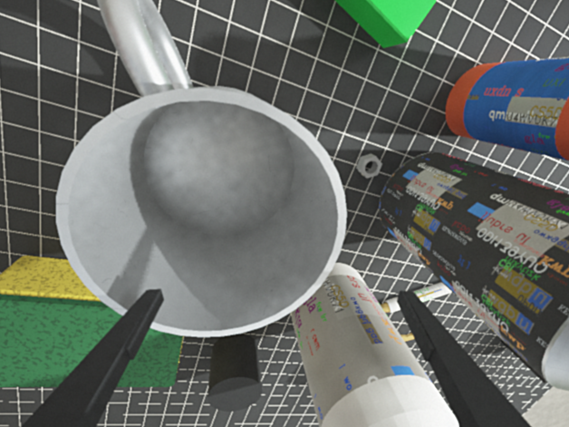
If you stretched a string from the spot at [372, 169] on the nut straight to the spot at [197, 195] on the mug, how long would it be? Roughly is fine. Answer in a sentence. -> It comes to 11 cm.
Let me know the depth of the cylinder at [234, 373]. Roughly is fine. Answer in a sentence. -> It's 19 cm away.
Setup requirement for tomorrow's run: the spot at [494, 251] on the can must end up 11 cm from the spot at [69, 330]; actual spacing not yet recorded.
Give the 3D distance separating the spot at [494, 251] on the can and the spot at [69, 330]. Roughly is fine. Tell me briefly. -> About 21 cm apart.
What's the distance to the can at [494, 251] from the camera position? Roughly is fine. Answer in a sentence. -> The depth is 11 cm.
